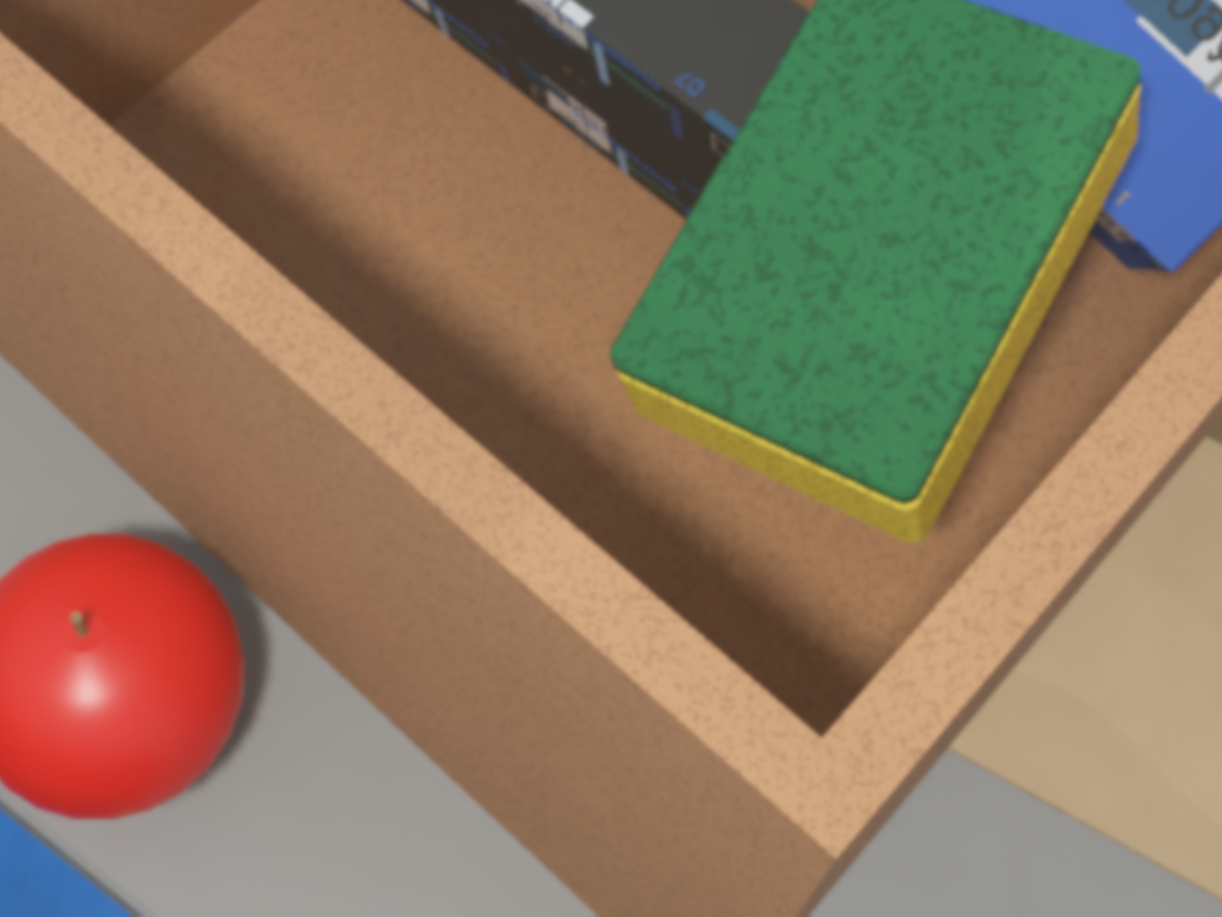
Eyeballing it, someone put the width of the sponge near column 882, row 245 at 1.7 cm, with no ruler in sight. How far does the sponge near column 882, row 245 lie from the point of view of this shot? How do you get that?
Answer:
Real size ≈ 7.5 cm
Endpoints: (727, 152), (1040, 318)
Size in pixels = √((1040 - 727)² + (318 - 152)²) = 354 px
Focal length ≈ 2070 px
Depth = focal length · real size / size in pixels = 2070 · 7.5 / 354 = 43.9 cm
